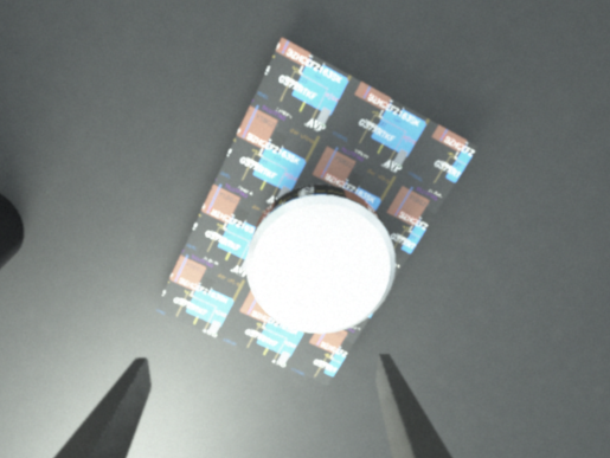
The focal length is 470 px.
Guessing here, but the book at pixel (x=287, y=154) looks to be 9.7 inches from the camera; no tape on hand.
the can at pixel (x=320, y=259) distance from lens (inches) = 10.3
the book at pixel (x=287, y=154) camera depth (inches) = 11
